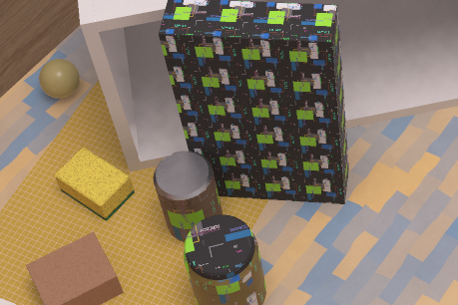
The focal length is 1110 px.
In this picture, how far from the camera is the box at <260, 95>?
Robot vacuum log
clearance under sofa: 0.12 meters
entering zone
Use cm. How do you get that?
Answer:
Actual size ≈ 20.1 cm
Opposite edges: (175, 97), (343, 104)
Size in pixels = √((343 - 175)² + (104 - 97)²) = 168 px
Distance = focal length · actual size / size in pixels = 1110 · 20.1 / 168 = 132.8 cm
